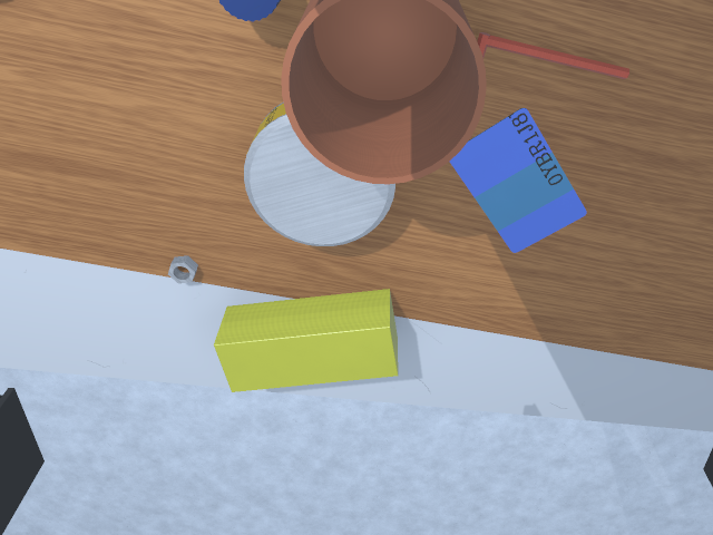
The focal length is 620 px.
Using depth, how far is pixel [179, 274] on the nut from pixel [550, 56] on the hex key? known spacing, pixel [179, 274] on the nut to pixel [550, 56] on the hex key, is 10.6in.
10.6in.
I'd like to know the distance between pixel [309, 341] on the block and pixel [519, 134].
About 7.2in.
